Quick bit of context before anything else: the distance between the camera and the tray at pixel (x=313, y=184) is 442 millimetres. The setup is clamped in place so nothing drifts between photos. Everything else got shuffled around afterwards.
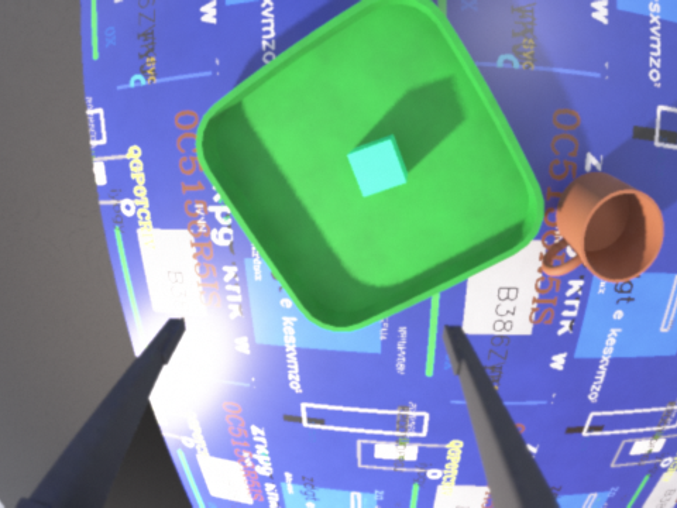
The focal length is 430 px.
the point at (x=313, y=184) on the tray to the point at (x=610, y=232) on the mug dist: 323 millimetres.
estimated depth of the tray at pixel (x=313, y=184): 442 millimetres.
